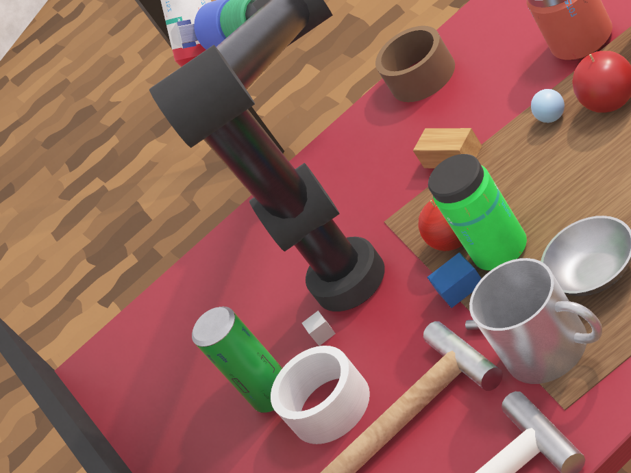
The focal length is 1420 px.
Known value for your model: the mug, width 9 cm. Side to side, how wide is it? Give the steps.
Physical span = 9.0 cm (given)
There's nothing to calculate: the width is 9.0 cm.
